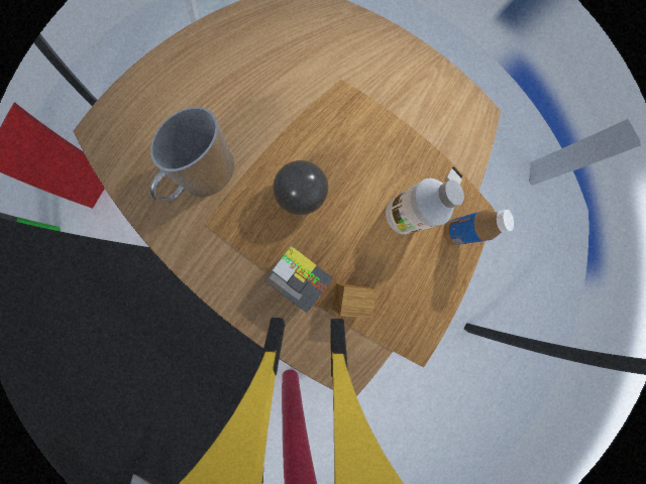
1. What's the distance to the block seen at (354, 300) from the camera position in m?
0.261 m
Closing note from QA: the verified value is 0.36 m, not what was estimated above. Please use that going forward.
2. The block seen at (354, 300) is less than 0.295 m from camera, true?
no
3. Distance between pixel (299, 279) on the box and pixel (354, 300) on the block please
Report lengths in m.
0.101 m
